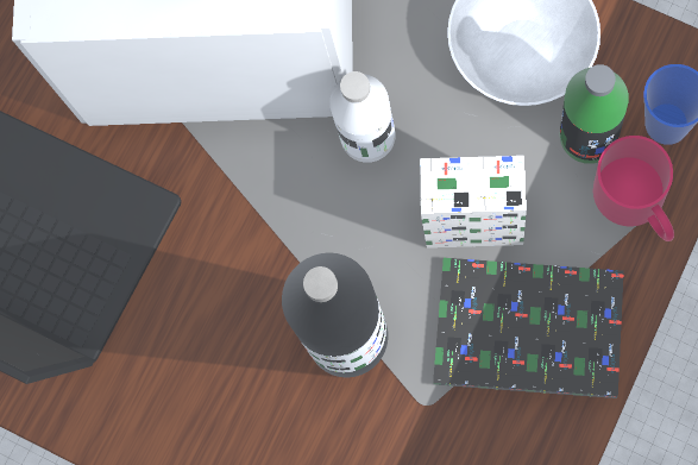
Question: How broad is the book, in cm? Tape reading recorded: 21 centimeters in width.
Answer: 21

